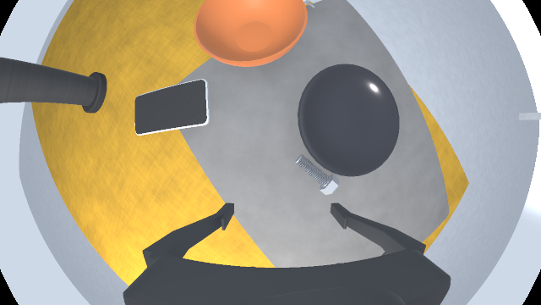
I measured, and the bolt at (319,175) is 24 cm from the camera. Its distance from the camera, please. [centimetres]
24 cm

